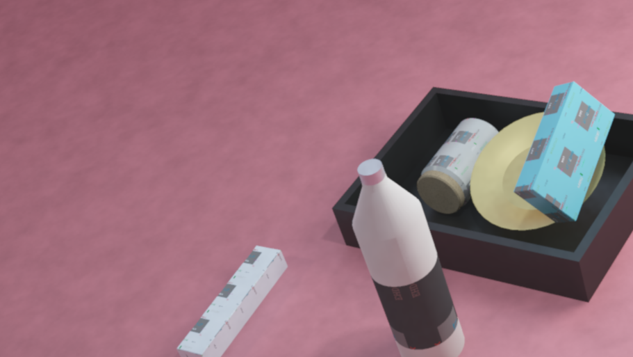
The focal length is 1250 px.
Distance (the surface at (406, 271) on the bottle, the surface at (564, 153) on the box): 0.3 metres
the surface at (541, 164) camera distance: 1.6 metres
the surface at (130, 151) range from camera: 2.3 metres
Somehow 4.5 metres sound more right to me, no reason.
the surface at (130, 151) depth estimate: 2.3 metres
